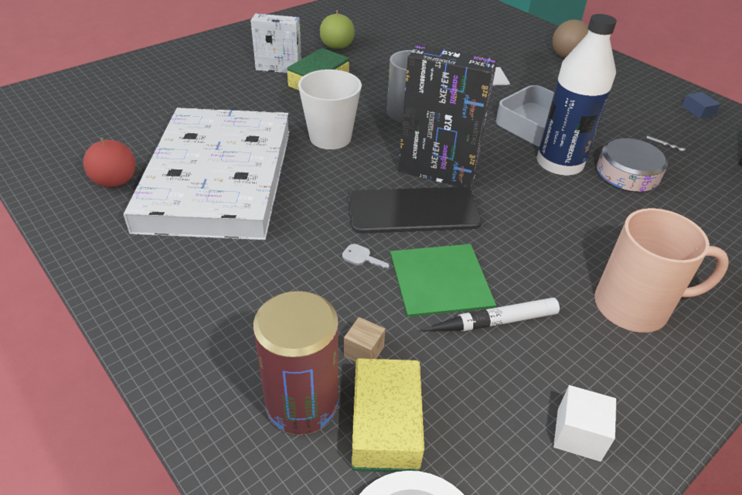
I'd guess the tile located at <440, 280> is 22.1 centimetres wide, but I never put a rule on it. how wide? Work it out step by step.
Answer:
Distance: about 67.3 cm
Edge pixels: (399, 283), (483, 275)
Size in the image = sqrt((483 - 399)^2 + (283 - 275)^2) = 84 px
Focal length: about 600 px
True size = distance * size in the image / focal length = 67.3 * 84 / 600 = 9.4 cm
